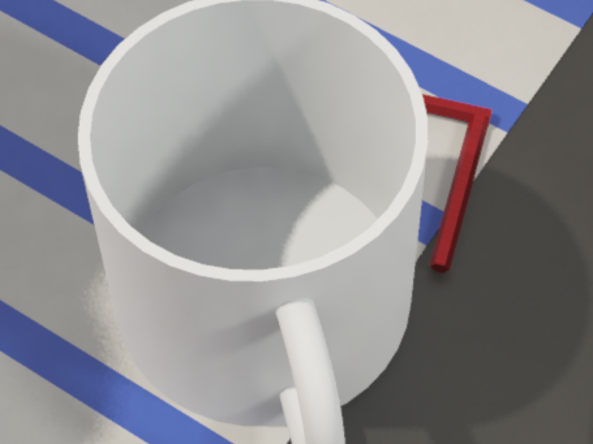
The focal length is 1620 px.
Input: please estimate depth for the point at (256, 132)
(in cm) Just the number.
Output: 49
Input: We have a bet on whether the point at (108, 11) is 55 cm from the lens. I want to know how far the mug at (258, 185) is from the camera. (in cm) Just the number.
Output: 50
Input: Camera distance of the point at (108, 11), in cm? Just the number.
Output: 54
